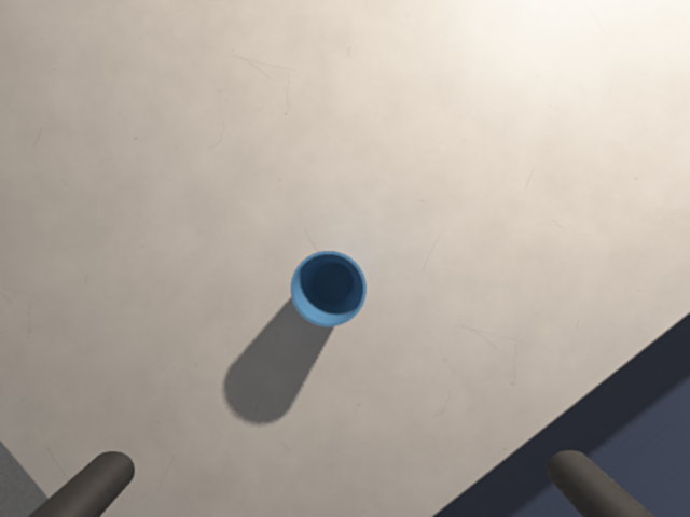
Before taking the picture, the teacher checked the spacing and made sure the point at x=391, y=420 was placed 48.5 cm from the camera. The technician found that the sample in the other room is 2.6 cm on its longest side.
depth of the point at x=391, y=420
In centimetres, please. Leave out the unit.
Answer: 48.5
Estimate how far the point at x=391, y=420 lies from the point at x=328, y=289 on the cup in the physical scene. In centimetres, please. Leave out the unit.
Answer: 16.3
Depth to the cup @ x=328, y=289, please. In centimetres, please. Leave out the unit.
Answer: 47.9
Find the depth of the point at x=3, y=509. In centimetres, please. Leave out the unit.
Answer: 133.4
